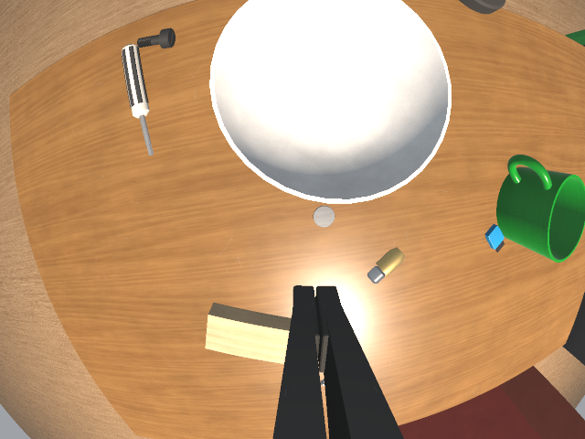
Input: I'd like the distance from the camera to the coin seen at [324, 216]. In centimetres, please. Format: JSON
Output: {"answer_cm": 23.3}
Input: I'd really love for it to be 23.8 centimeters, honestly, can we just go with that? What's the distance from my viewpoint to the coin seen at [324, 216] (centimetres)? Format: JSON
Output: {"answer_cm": 23.3}
